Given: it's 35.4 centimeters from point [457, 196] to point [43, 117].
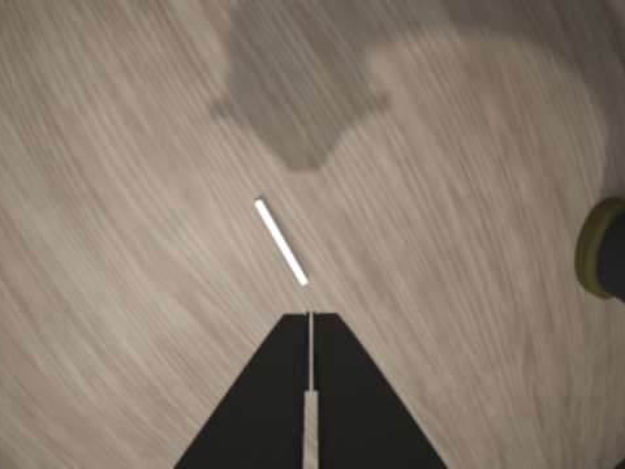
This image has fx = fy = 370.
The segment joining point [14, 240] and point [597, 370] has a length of 68.1 centimeters.
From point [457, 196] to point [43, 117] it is 35.4 centimeters.
